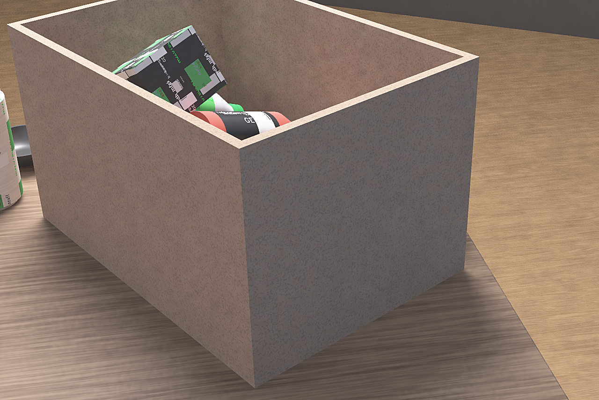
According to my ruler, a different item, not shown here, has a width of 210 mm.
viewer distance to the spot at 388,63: 873 mm
